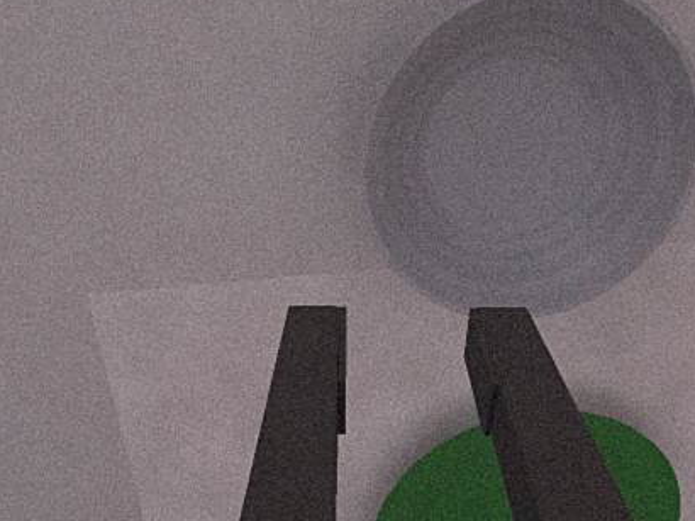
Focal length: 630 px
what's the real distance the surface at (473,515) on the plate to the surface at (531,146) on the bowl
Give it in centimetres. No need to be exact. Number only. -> 22
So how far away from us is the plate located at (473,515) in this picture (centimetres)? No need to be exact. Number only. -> 37
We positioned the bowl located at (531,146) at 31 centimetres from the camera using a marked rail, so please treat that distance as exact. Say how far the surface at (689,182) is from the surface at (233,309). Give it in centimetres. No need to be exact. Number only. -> 23
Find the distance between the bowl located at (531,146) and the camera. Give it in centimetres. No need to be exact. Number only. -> 31
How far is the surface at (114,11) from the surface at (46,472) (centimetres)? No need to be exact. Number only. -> 27
